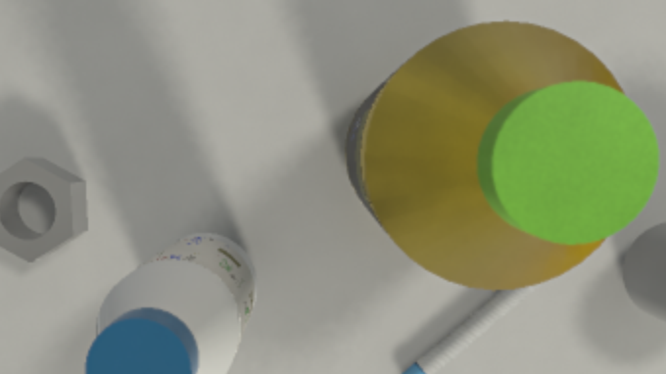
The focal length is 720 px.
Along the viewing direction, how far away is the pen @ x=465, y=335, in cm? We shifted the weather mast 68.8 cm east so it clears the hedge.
Approximately 31 cm

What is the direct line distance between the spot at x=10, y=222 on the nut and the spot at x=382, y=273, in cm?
Approximately 16.4 cm

